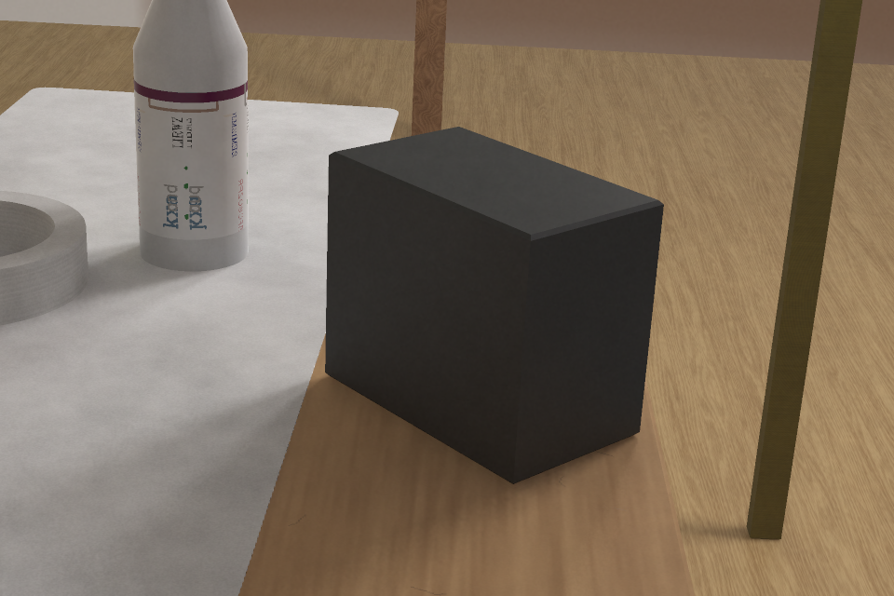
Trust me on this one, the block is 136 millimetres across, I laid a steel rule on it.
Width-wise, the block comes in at 136 millimetres.
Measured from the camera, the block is 559 millimetres away.
